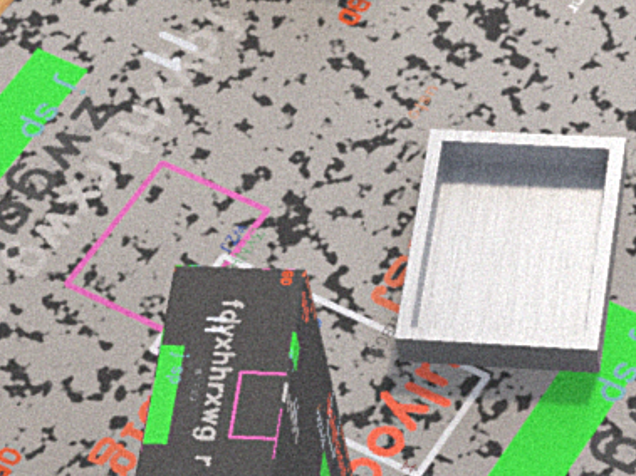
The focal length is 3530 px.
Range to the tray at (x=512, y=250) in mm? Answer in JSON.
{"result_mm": 1353}
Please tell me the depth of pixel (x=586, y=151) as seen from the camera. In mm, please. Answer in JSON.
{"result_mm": 1363}
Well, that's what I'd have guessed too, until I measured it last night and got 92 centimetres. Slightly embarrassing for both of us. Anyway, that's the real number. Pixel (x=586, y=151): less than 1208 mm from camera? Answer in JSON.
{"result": true}
